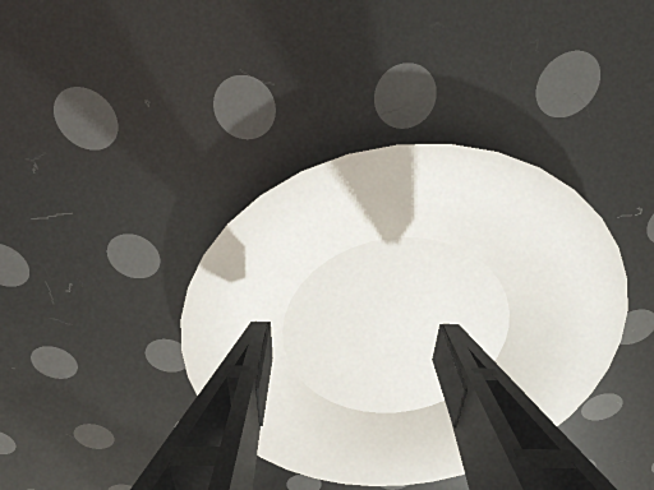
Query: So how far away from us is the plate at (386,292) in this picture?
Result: 0.135 m
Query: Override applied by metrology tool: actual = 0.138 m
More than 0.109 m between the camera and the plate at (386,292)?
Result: yes
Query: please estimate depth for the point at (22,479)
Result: 0.192 m
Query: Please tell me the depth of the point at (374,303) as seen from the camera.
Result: 0.14 m
